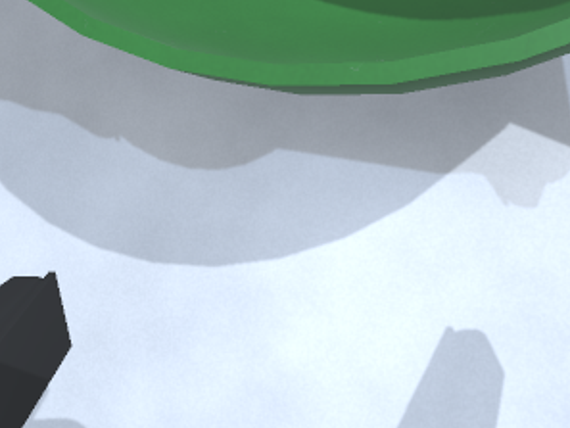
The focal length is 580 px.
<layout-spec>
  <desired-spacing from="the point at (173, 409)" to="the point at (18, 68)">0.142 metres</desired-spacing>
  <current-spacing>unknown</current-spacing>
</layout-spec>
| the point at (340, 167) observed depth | 0.136 metres |
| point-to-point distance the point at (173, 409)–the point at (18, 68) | 0.104 metres |
